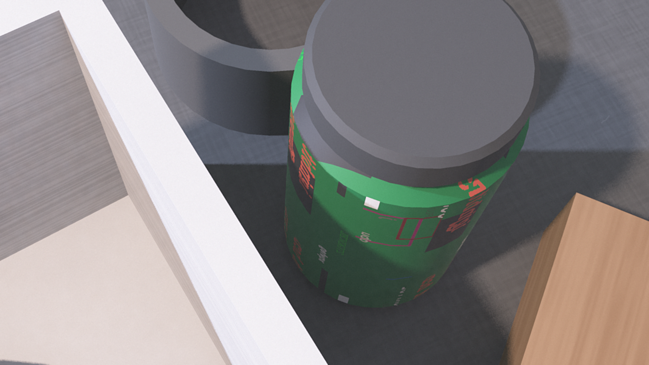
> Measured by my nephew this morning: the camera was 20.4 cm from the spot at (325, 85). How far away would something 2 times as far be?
40.8 cm
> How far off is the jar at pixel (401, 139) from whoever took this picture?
About 19.9 cm
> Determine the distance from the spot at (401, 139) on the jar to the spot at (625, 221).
About 12 cm
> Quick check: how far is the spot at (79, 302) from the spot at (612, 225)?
About 18.3 cm
